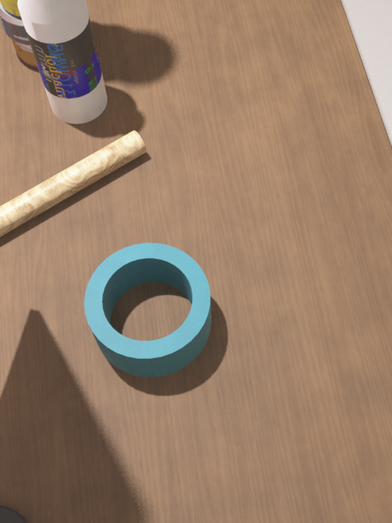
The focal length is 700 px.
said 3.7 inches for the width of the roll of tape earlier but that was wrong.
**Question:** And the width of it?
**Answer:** Approx. 4.1 inches.

